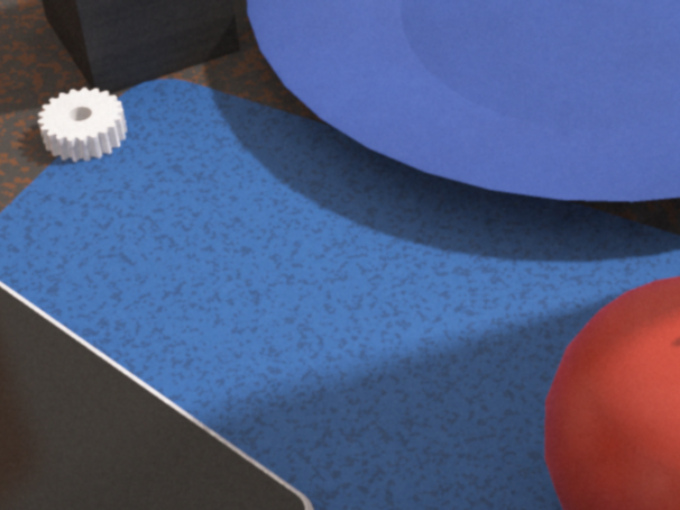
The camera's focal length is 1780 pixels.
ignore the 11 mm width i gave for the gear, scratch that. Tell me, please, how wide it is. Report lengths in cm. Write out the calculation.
Distance from the camera ≈ 57.7 cm
Edges: (42, 133), (123, 115)
Size in the image = √((123 - 42)² + (133 - 115)²) = 83 px
Real size = distance from the camera · size in the image / focal length = 57.7 · 83 / 1780 = 2.7 cm
